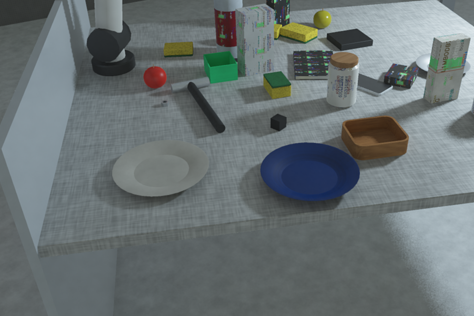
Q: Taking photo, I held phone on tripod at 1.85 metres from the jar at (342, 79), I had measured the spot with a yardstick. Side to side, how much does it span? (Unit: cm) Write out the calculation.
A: Depth ≈ 185.0 cm (from the question)
Opposite edges: (327, 78), (357, 81)
Span in pixels = √((357 − 327)² + (81 − 78)²) = 30 px
Focal length ≈ 540 px
True span = depth × span in pixels ÷ focal length = 185.0 × 30 ÷ 540 = 10.3 cm
